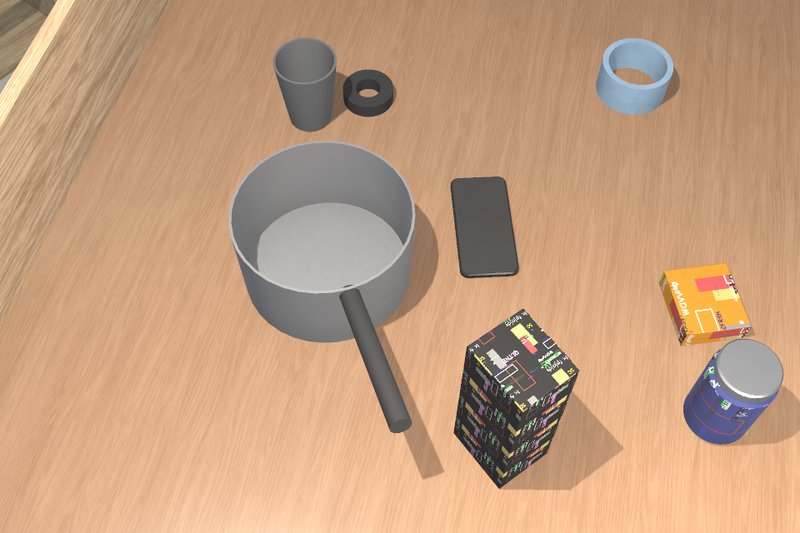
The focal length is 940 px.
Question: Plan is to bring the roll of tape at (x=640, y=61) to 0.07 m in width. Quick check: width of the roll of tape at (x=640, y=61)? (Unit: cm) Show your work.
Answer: Distance from the camera ~ 120.4 cm
Endpoints: (600, 67), (667, 85)
Size in pixels = sqrt((667 - 600)**2 + (85 - 67)**2) = 69 px
Actual size = distance from the camera * size in pixels / focal length = 120.4 * 69 / 940 = 8.8 cm
